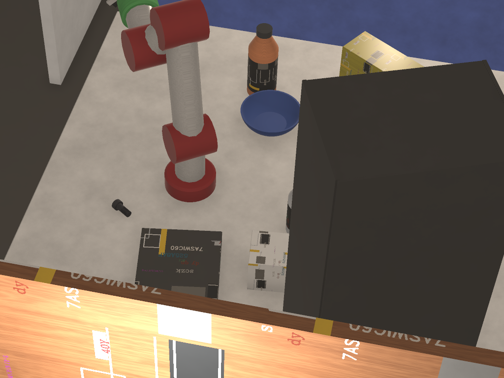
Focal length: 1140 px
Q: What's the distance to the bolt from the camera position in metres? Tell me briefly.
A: Estimated at 1.98 m.
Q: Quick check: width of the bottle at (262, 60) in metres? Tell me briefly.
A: Somewhere near 0.06 m.
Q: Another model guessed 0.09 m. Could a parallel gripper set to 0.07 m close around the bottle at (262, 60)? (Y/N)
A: Y
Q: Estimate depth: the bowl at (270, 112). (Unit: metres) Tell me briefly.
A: Looks like 2.17 m.
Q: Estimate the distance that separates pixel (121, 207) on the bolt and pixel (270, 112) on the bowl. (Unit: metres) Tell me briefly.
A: Roughly 0.37 m.
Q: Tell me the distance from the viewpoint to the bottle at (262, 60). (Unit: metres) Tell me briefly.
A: Estimated at 2.13 m.
